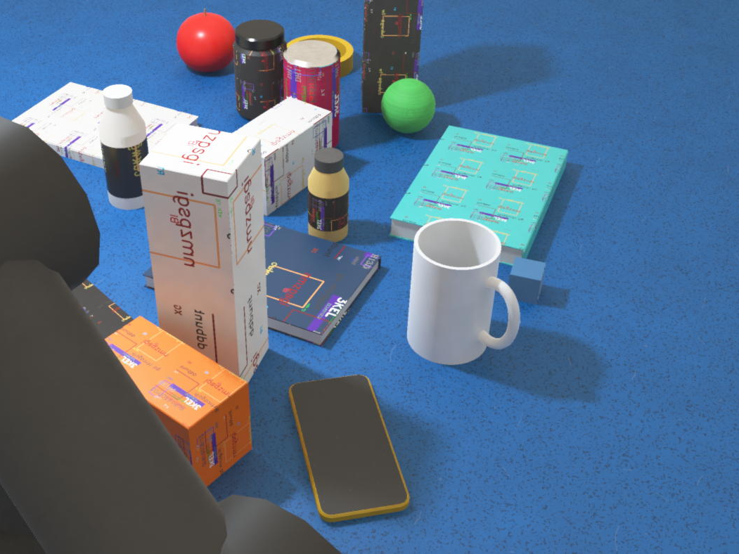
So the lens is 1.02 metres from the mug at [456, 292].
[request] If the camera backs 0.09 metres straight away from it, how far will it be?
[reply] 1.11 metres
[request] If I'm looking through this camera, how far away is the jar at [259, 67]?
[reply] ~1.41 metres
